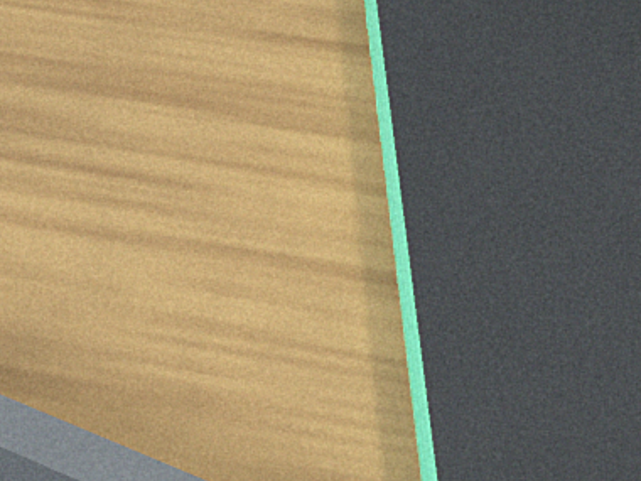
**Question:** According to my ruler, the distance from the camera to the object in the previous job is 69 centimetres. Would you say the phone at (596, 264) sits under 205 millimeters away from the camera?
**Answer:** No.

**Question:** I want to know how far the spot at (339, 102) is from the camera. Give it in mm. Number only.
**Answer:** 288

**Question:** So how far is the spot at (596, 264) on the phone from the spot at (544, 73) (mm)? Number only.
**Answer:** 47

